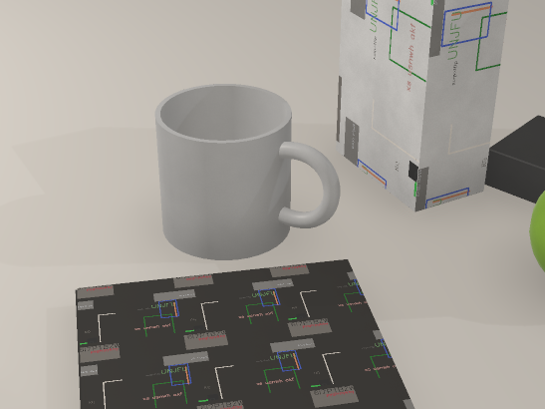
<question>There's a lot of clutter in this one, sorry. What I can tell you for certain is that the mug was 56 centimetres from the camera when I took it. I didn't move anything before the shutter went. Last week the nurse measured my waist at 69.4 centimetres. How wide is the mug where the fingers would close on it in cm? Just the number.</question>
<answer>10.1</answer>
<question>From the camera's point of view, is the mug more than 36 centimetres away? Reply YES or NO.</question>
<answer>YES</answer>
